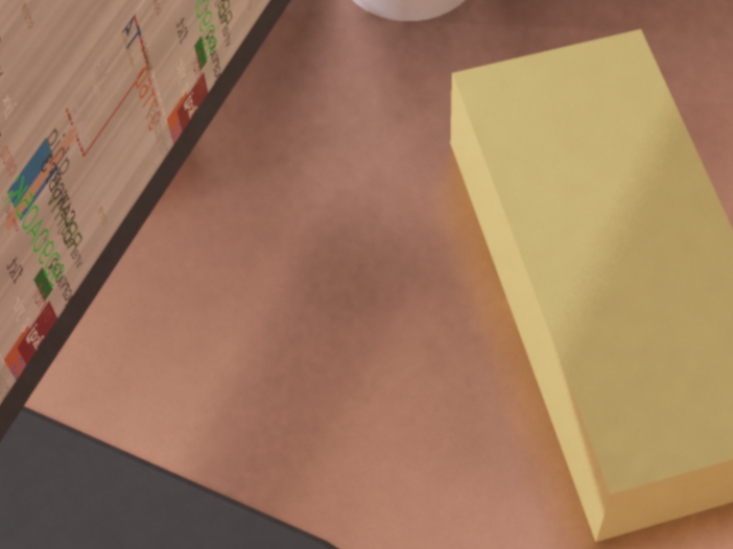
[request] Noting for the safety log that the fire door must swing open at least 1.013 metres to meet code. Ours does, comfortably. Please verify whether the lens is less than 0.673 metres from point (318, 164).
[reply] yes
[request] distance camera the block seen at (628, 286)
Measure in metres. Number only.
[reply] 0.387
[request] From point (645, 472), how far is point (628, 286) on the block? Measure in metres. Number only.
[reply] 0.054
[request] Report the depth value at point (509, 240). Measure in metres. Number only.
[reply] 0.404
